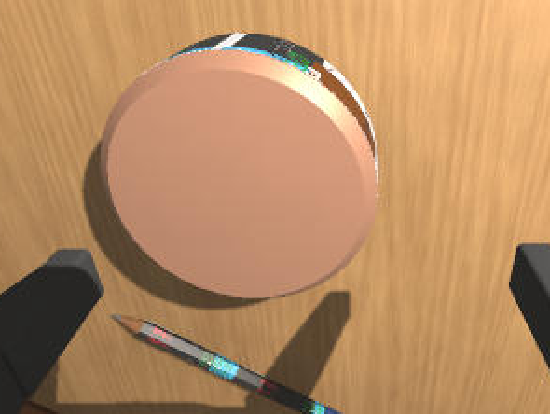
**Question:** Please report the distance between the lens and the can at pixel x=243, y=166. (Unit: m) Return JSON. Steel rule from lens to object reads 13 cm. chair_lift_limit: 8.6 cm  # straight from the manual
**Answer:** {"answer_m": 0.13}

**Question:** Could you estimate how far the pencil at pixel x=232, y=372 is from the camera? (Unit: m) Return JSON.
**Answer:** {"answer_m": 0.216}

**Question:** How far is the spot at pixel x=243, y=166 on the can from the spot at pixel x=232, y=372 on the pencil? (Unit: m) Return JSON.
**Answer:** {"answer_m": 0.123}

